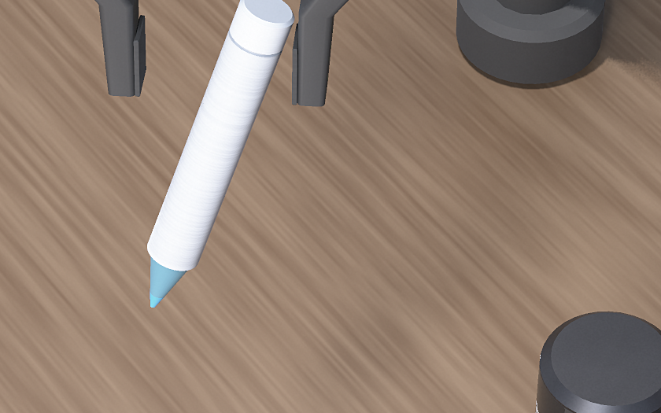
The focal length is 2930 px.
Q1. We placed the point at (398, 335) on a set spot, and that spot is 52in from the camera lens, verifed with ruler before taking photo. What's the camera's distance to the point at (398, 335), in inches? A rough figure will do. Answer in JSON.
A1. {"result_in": 52}

